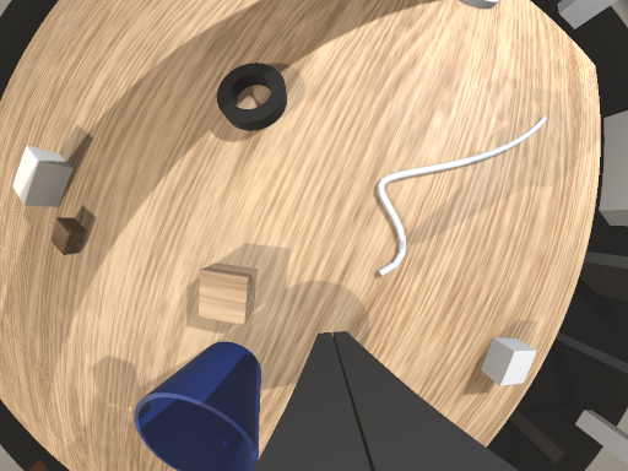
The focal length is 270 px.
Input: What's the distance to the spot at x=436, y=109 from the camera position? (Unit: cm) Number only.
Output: 20.1
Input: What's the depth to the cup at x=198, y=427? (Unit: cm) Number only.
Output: 15.3
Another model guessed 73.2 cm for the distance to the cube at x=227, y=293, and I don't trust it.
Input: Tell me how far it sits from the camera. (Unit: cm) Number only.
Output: 16.9
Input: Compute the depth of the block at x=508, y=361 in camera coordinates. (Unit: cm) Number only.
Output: 17.9
